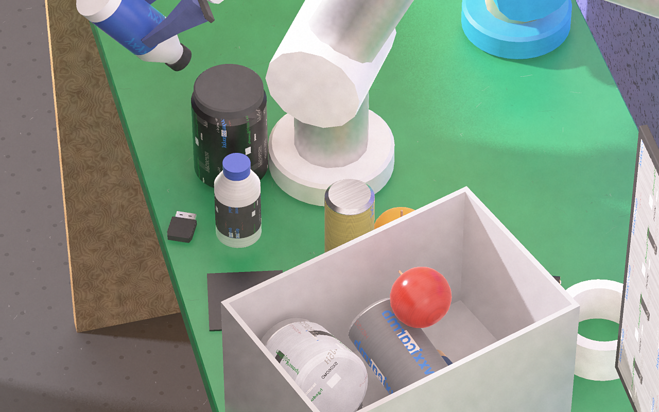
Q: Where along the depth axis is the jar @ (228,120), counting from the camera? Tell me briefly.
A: The jar @ (228,120) is at a depth of 3.31m.
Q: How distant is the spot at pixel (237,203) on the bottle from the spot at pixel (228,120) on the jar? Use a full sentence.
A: The 3D distance between the spot at pixel (228,120) on the jar and the spot at pixel (237,203) on the bottle comes to 0.1m.
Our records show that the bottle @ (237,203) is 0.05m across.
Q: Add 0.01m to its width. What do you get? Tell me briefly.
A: It works out to 0.06m.
